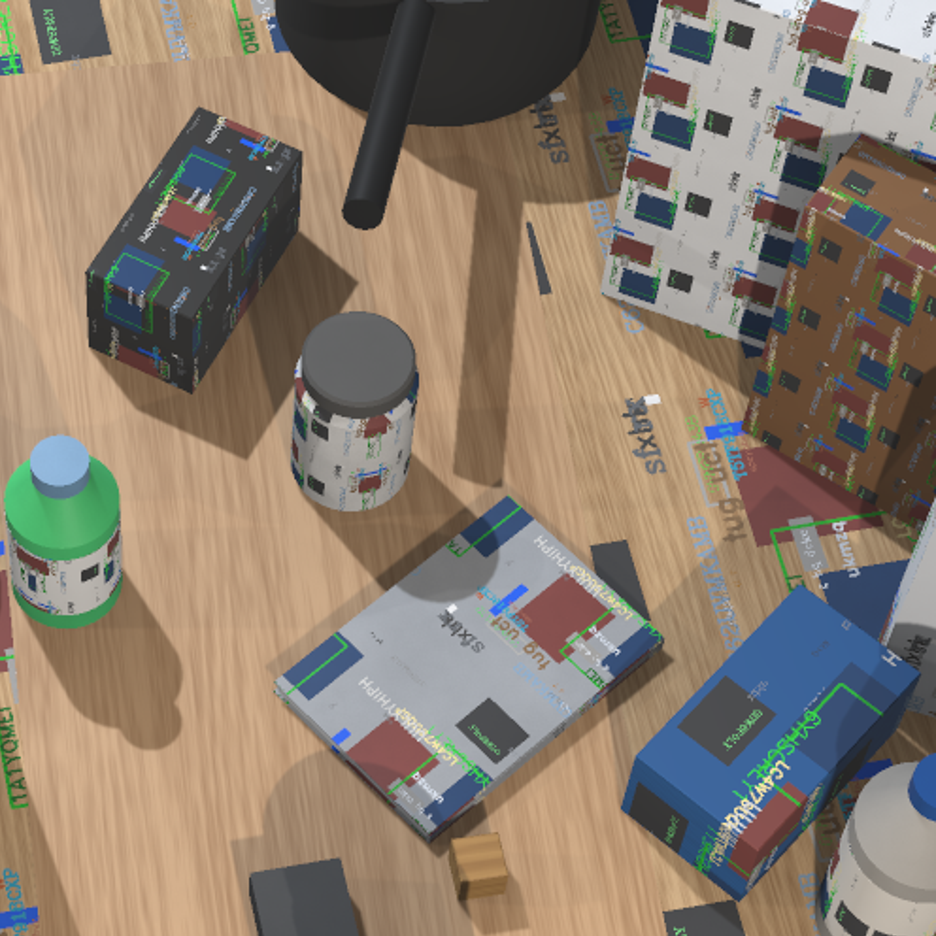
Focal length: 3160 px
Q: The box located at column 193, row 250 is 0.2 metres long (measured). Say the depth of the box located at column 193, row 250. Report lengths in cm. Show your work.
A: Real size = 20.0 cm, as given
Edges: (121, 360), (265, 137)
Size in pixels = √((265 - 121)² + (360 - 137)²) = 265 px
Depth = focal length × real size / size in pixels = 3160 × 20.0 / 265 = 238.5 cm
